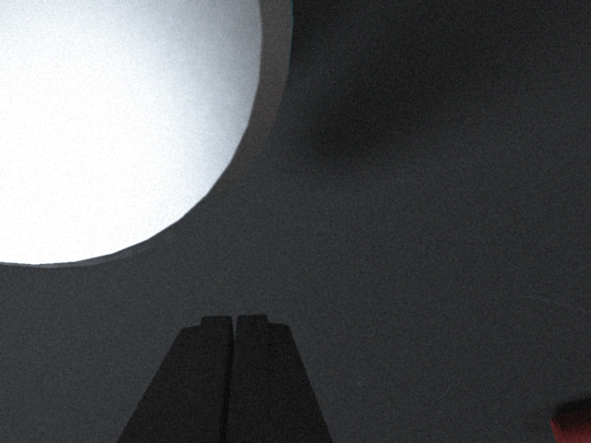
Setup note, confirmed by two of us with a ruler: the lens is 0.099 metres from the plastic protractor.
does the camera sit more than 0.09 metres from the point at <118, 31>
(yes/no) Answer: no
